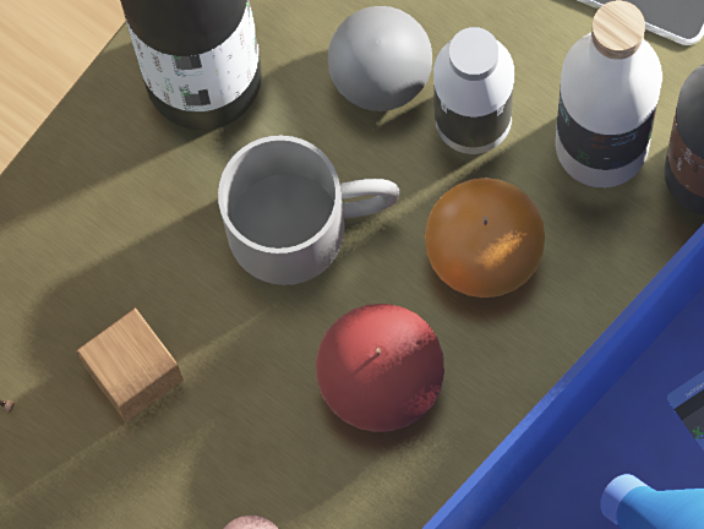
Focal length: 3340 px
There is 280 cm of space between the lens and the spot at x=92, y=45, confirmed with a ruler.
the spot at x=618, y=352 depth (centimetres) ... 190
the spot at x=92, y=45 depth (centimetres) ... 280
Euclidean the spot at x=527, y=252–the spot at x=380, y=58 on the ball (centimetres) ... 15
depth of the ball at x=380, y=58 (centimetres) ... 198
